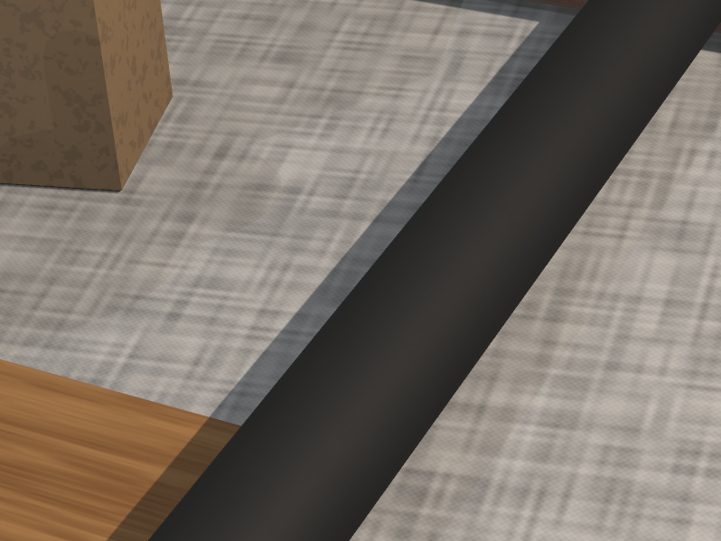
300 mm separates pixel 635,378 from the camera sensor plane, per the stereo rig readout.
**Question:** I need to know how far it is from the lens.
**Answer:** 300 mm

